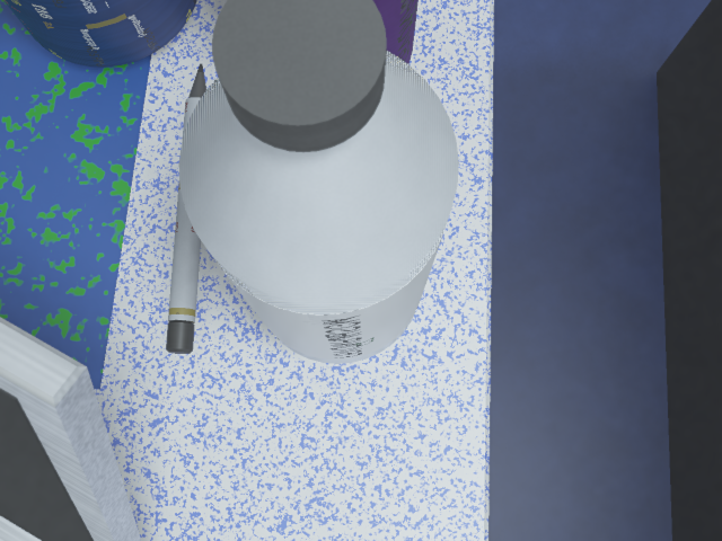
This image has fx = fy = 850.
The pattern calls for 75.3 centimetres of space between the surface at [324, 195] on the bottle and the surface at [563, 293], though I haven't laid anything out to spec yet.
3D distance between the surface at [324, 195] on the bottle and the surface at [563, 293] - 104.4 centimetres
